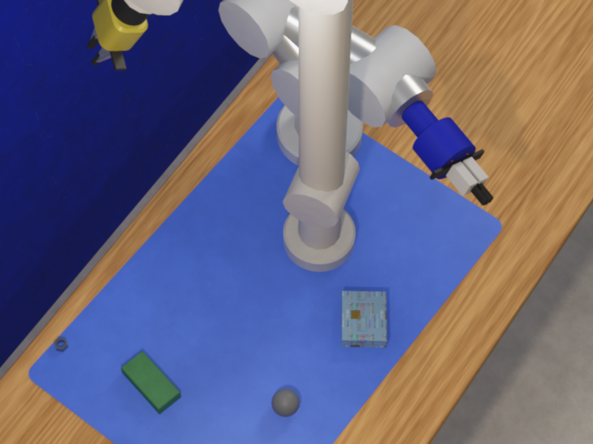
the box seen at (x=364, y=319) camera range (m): 2.3
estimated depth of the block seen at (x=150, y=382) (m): 2.3
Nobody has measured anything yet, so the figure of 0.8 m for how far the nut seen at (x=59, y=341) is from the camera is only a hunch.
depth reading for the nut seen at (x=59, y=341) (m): 2.3
